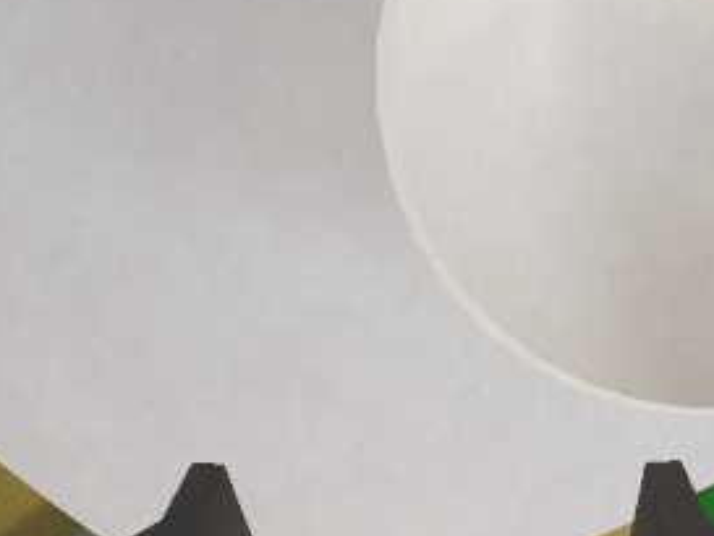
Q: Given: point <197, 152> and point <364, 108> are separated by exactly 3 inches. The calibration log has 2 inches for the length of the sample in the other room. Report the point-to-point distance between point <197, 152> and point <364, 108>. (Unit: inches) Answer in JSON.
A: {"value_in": 3}
